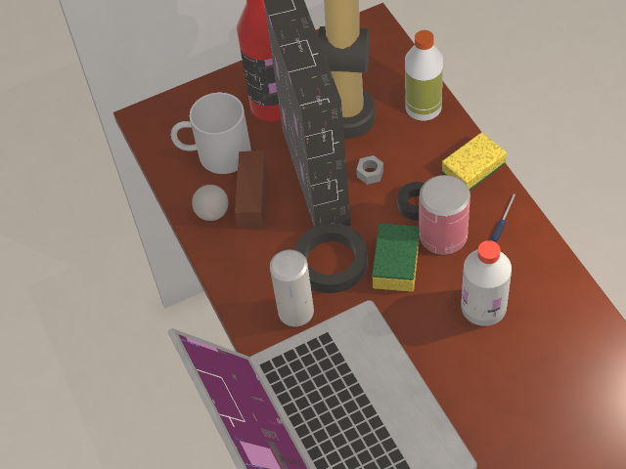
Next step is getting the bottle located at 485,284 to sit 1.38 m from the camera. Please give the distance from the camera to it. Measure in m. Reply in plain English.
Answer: Measured from the camera, the bottle located at 485,284 is 1.63 m away.
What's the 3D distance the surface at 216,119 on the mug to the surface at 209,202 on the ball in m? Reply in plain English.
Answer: As the crow flies, the surface at 216,119 on the mug to the surface at 209,202 on the ball is 0.18 m.
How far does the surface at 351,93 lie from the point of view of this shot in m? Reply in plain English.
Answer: The distance from the camera to the surface at 351,93 is 1.87 m.
